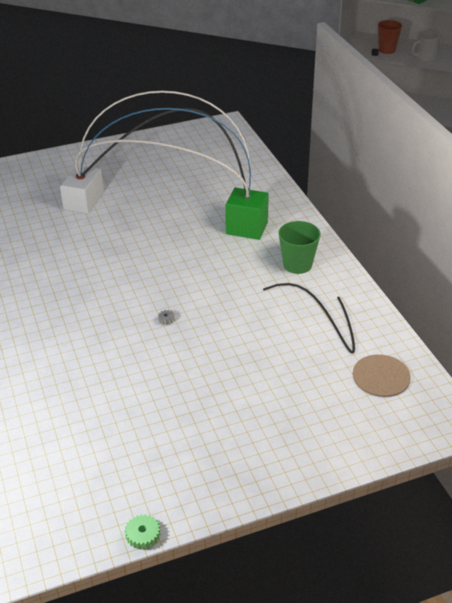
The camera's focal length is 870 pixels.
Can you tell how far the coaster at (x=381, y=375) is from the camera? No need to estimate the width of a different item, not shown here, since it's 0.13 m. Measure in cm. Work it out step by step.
Actual span ~ 10.3 cm
Edges: (352, 375), (410, 375)
Apparent span = 410 - 352 = 58 px
Depth = focal length * actual span / apparent span = 870 * 10.3 / 58 = 154.5 cm
